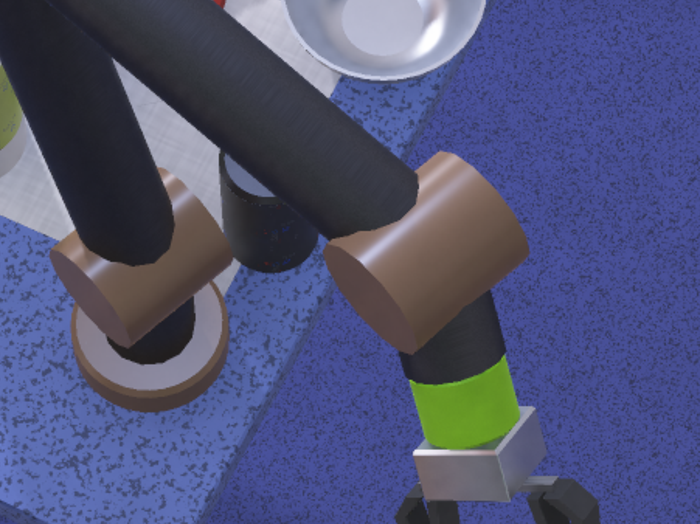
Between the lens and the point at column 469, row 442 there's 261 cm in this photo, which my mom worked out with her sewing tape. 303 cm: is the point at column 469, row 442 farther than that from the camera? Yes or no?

No

